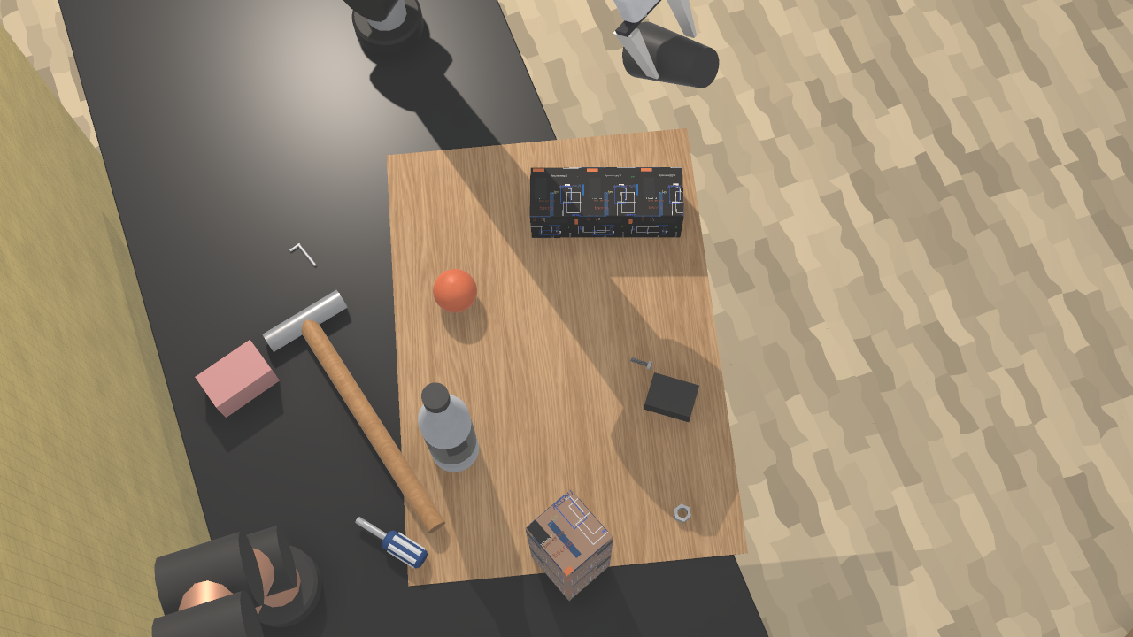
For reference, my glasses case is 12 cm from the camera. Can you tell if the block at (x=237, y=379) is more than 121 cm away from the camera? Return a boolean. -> true
